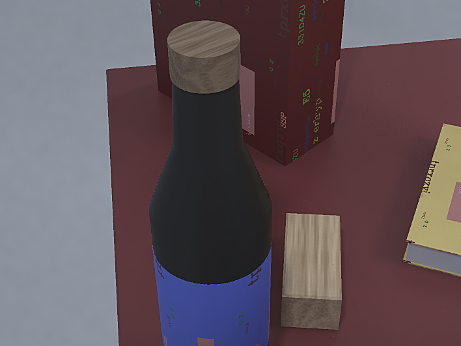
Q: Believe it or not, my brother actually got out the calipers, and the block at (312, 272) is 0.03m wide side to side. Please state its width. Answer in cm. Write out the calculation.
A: Real span ≈ 3.0 cm (as stated)
No estimate is needed, so the answer is 3.0 cm.
